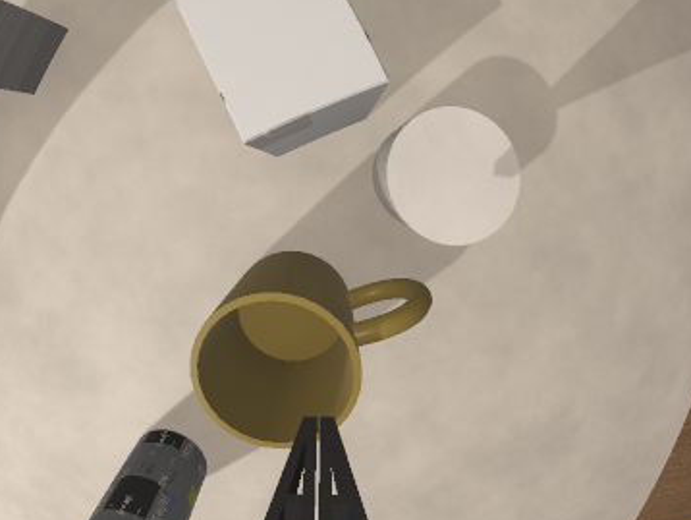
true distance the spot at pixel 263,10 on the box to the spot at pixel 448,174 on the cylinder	3.7 inches.
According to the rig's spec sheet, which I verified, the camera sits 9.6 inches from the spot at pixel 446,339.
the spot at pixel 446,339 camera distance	9.6 inches.
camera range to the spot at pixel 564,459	10.5 inches.
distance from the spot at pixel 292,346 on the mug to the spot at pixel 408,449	4.2 inches.
